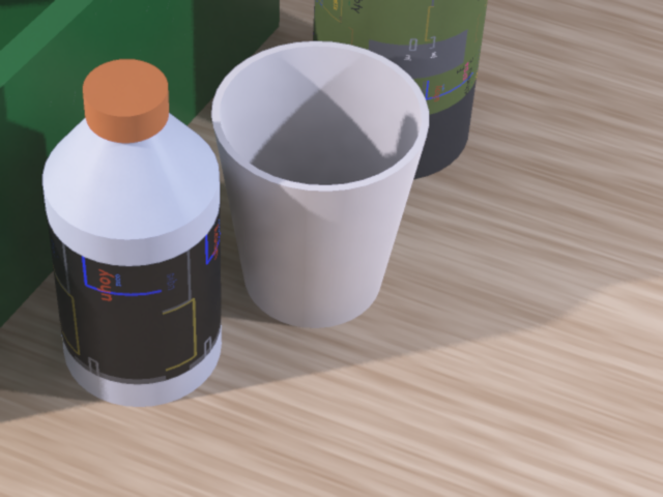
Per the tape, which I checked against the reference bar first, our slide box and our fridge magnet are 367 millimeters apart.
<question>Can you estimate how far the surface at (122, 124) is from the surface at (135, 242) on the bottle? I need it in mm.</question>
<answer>46</answer>
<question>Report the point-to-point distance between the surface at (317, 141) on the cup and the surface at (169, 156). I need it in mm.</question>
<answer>124</answer>
